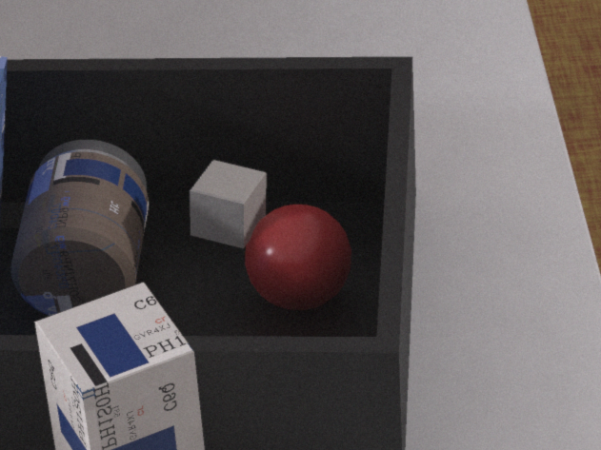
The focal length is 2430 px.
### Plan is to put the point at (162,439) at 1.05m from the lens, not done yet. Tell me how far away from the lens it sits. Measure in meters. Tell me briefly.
The point at (162,439) has a depth from the camera of 1.34m.

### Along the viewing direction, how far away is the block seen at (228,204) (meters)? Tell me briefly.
Along the camera's viewing axis, the block seen at (228,204) is 1.6m out.

